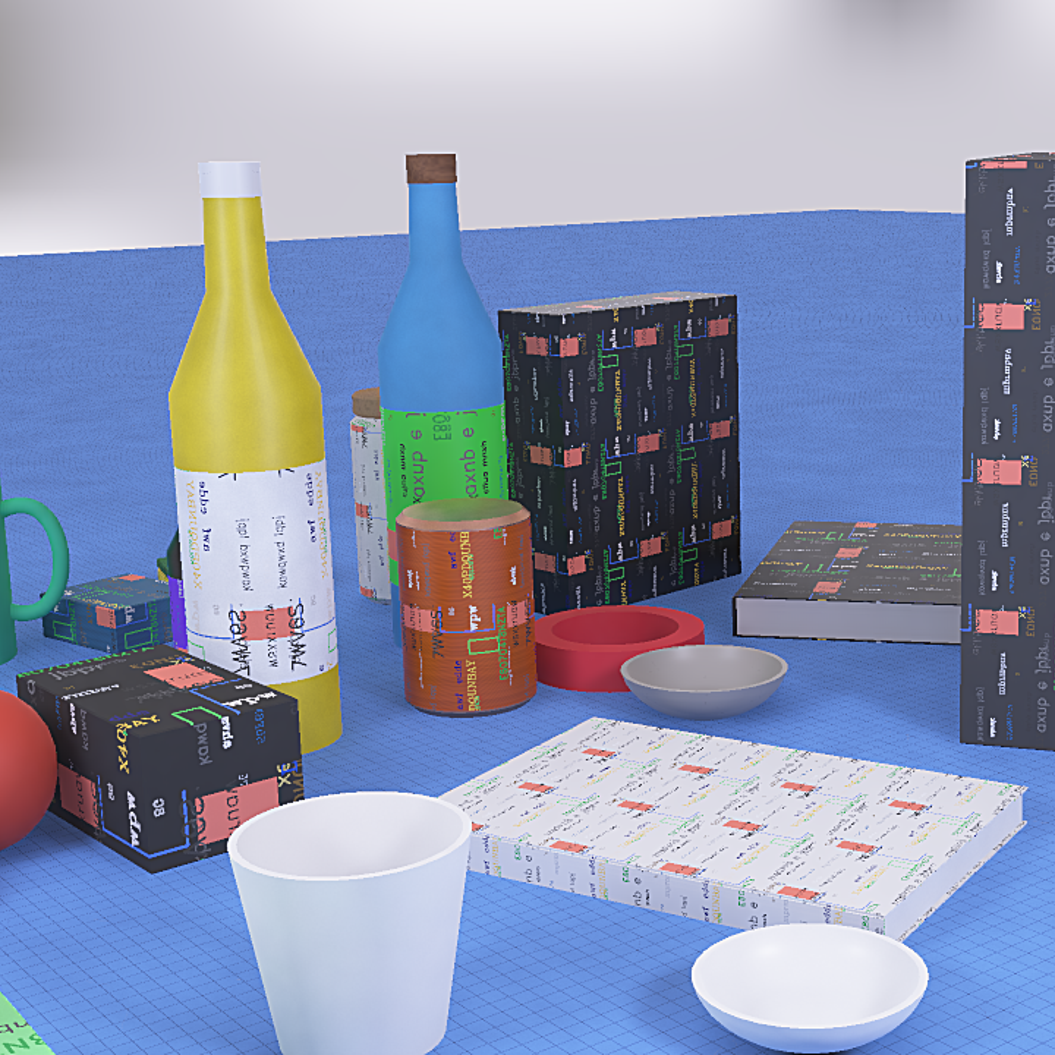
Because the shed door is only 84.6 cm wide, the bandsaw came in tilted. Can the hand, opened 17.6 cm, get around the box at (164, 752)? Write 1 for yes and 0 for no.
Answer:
1
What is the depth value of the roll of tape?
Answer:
114.8 cm
